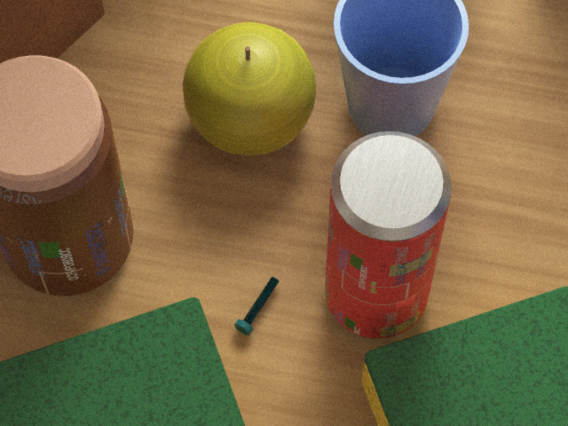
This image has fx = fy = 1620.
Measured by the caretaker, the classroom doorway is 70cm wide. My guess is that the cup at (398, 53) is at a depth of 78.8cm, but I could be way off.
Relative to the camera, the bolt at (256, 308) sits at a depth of 81.8cm.
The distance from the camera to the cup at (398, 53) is 86.6cm.
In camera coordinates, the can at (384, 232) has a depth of 69.8cm.
